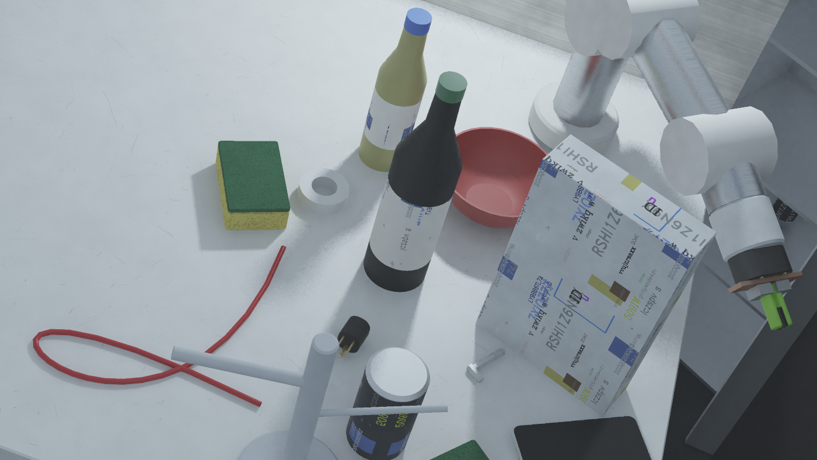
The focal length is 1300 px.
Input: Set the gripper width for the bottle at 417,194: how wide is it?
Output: ~0.07 meters
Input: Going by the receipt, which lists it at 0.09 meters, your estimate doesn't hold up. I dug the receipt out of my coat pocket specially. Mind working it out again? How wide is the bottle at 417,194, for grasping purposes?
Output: 0.09 meters
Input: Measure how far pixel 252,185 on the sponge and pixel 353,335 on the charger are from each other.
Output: ~0.29 meters
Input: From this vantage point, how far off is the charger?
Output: ~1.74 meters
